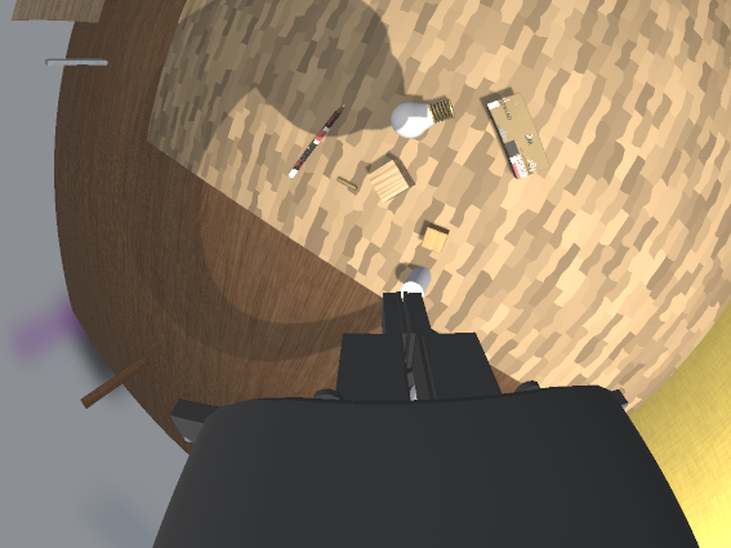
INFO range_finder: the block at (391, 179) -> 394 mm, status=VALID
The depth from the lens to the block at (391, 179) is 394 mm.
